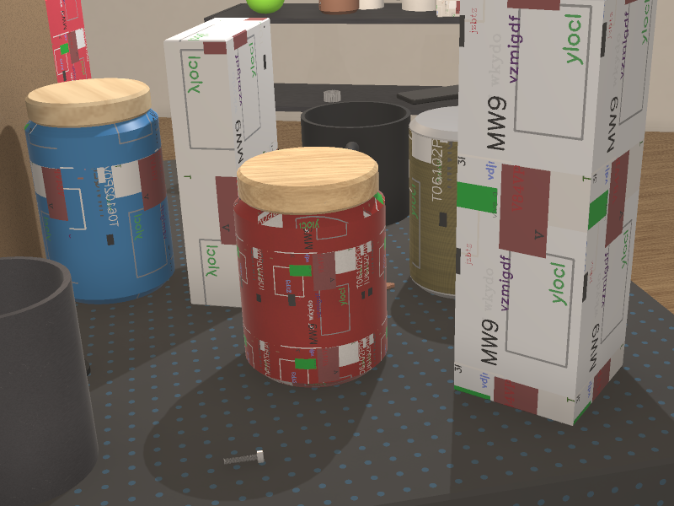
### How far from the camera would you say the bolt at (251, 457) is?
42.9 centimetres

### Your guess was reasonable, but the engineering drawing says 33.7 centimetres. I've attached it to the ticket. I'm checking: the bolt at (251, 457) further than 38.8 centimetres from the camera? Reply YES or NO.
NO

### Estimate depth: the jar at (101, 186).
44.3 centimetres

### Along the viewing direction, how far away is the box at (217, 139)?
42.8 centimetres

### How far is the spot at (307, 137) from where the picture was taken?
55.2 centimetres

